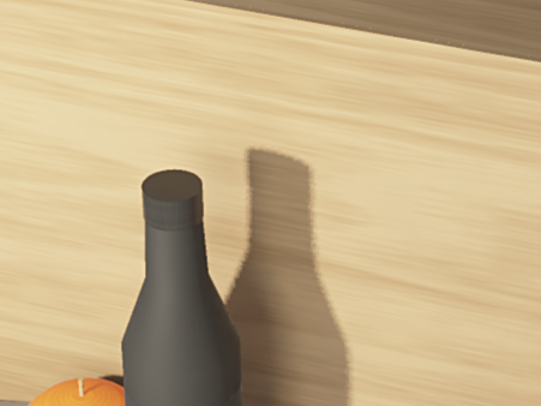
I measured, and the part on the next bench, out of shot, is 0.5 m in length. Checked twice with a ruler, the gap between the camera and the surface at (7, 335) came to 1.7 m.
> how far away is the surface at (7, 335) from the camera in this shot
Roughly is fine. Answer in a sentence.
The depth is 1.7 m.
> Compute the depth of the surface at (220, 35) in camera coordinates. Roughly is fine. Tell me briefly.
1.5 m from the camera.
